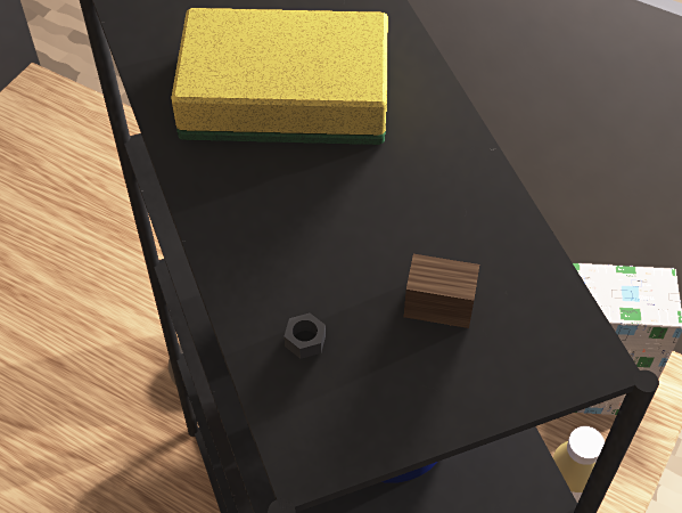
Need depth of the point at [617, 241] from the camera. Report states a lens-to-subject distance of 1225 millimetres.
1225 millimetres
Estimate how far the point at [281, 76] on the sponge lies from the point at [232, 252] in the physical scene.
75 millimetres
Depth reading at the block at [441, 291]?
373 millimetres
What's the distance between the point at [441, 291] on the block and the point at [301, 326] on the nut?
52 millimetres
